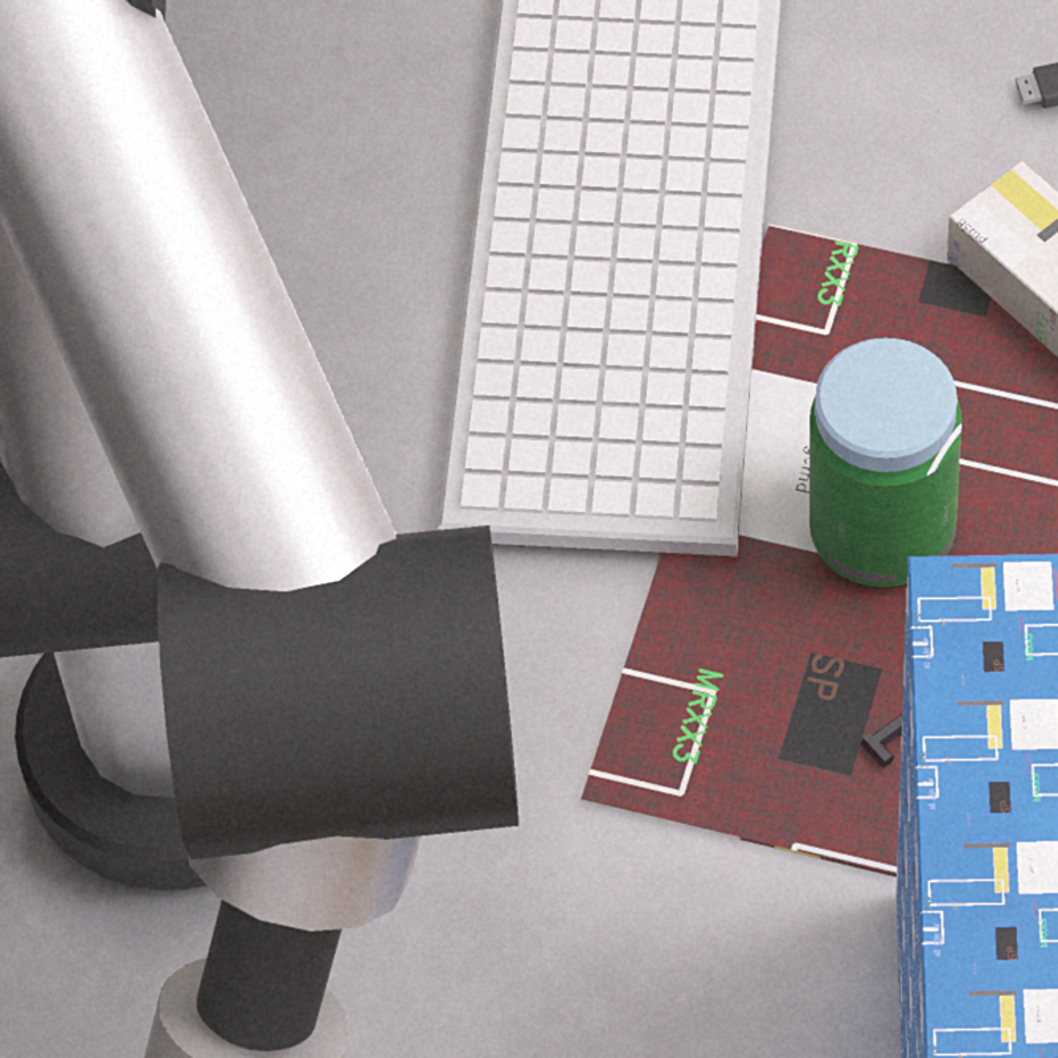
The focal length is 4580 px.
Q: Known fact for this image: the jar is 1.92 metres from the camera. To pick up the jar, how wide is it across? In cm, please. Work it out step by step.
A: Depth = 192.0 cm (as stated)
Edges: (810, 462), (959, 462)
Size in pixels = 959 - 810 = 149 px
Real size = depth · size in pixels / focal length = 192.0 · 149 / 4580 = 6.2 cm
